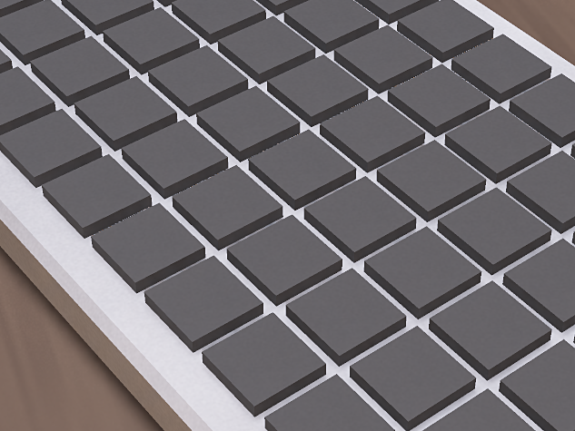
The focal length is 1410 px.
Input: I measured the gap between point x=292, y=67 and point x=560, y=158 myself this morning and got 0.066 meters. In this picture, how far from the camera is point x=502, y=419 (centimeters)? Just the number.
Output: 24.3
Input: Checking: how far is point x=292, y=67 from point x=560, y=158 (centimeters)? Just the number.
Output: 6.6
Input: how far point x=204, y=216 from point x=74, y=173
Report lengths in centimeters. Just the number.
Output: 3
